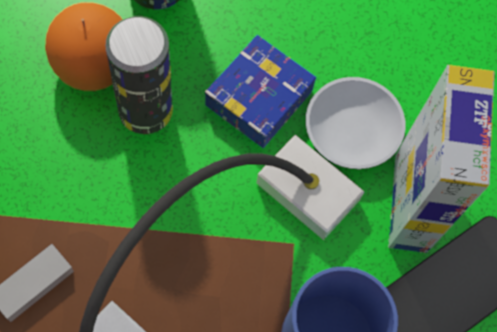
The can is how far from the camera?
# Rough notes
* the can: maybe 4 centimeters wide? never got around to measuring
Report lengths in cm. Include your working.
Real size ≈ 5.1 cm
Edges: (111, 76), (170, 73)
Size in pixels = sqrt((170 - 111)^2 + (76 - 73)^2) = 59 px
Focal length ≈ 860 px
Depth = focal length * real size / size in pixels = 860 * 5.1 / 59 = 74.3 cm
